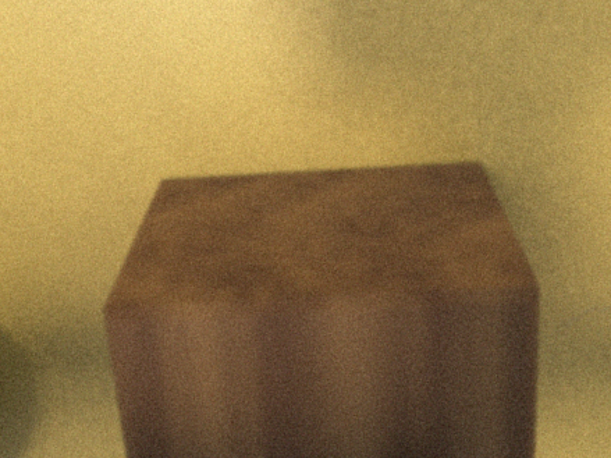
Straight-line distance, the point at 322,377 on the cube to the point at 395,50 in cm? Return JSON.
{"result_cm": 4.8}
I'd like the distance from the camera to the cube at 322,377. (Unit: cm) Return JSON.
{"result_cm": 9.8}
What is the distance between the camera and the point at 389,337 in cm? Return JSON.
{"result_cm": 9.7}
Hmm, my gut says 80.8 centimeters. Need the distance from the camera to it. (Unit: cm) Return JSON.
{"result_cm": 9.7}
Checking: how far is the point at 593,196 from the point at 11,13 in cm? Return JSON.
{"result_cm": 7.7}
